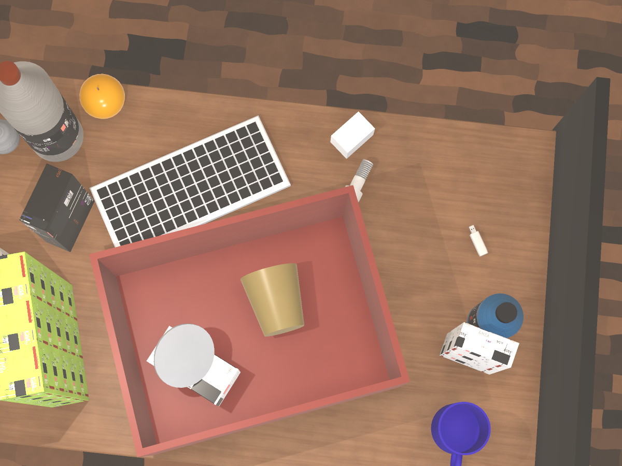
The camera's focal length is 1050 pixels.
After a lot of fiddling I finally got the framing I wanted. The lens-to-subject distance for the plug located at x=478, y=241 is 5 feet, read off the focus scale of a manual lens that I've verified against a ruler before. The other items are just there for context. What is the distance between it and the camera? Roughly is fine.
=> 5 feet
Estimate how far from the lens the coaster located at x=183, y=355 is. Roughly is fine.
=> 5 feet
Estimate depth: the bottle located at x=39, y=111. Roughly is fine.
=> 4 feet
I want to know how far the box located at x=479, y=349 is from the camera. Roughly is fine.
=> 4 feet
